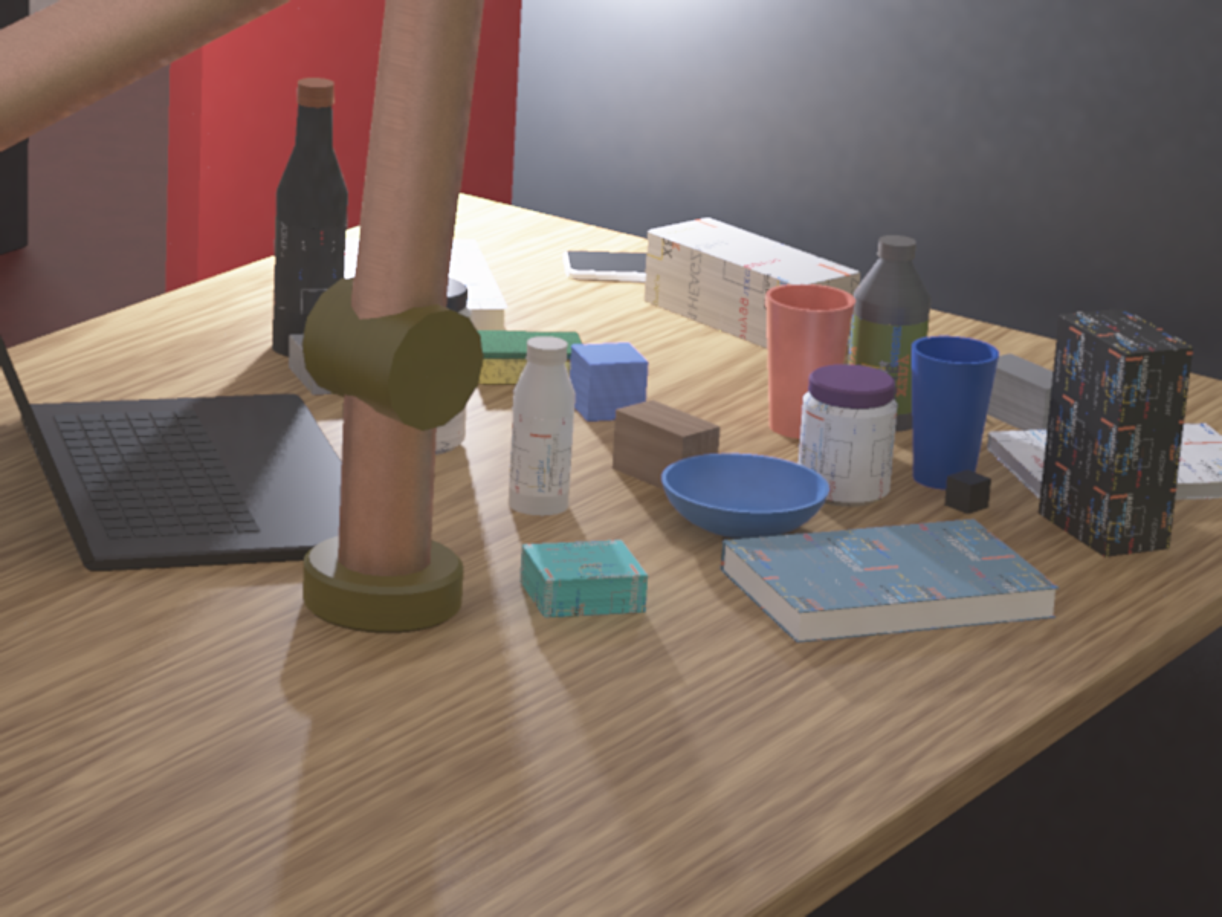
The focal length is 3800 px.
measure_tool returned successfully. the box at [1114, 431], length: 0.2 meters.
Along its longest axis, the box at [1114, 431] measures 0.2 meters.
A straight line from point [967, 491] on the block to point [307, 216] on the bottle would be 0.7 meters long.
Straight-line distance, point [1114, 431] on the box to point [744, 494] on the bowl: 0.3 meters.
